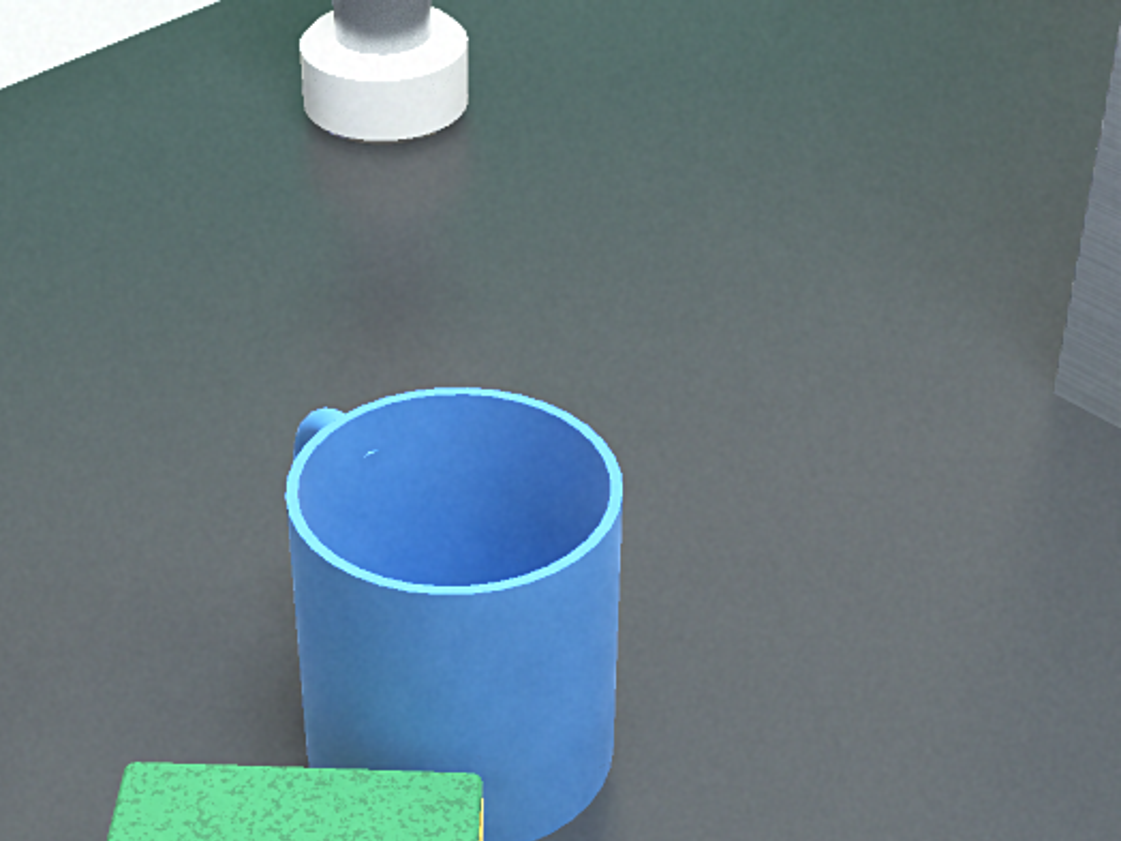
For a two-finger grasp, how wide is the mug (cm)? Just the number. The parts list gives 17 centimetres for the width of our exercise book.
8.5
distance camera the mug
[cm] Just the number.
56.1
